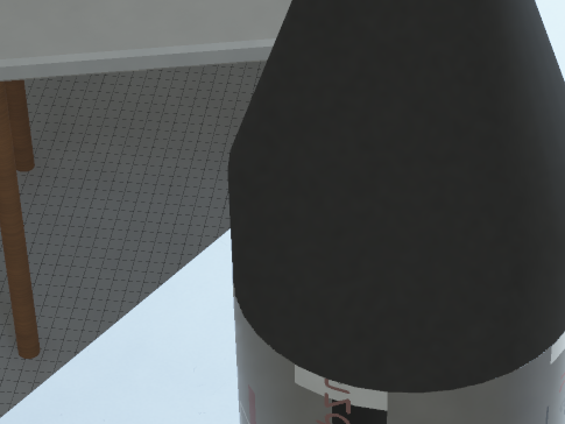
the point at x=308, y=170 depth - 334mm
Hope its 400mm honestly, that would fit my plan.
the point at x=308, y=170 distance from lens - 334mm
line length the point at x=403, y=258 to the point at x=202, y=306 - 209mm
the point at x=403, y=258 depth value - 332mm
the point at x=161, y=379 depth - 517mm
